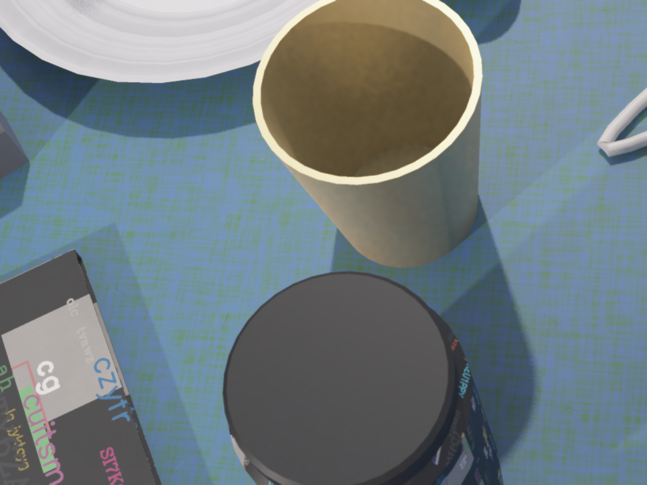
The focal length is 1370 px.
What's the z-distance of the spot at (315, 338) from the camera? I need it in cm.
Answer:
Approximately 47 centimetres
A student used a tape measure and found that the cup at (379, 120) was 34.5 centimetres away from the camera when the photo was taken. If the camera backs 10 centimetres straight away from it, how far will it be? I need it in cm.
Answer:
44.5 centimetres
